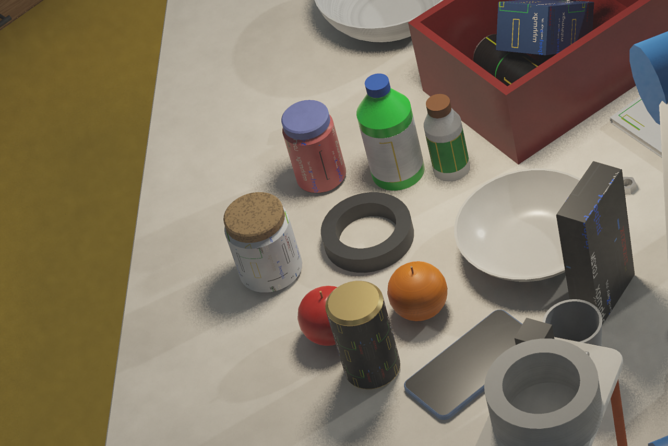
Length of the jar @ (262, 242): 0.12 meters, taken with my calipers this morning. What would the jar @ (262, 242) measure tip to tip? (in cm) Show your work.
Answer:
Real size = 12.0 cm, as given
There's nothing to calculate: the length is 12.0 cm.
